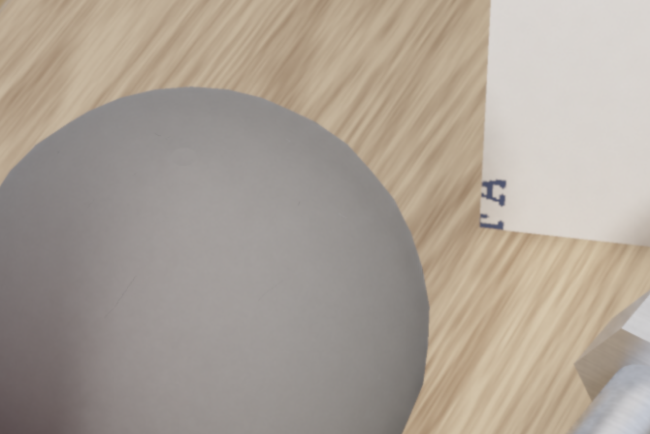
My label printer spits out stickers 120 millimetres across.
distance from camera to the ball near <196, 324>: 402 millimetres
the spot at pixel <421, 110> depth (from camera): 514 millimetres
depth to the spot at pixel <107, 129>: 420 millimetres
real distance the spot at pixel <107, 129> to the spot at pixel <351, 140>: 95 millimetres
